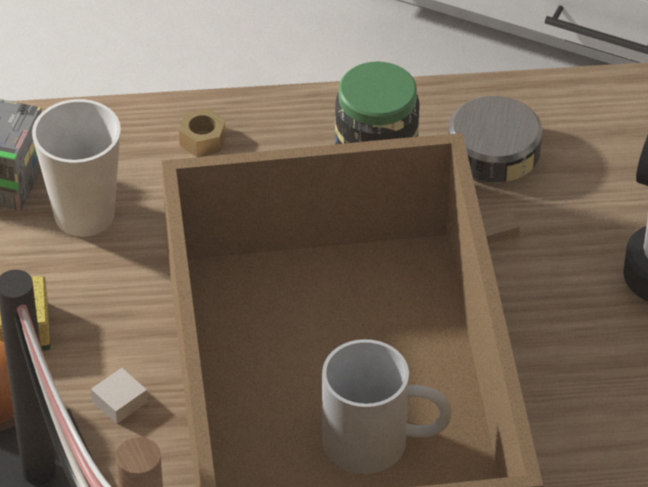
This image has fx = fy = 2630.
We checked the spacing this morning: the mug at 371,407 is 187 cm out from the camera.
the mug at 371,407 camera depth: 187 cm.
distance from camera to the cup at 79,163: 201 cm.
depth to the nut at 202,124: 216 cm.
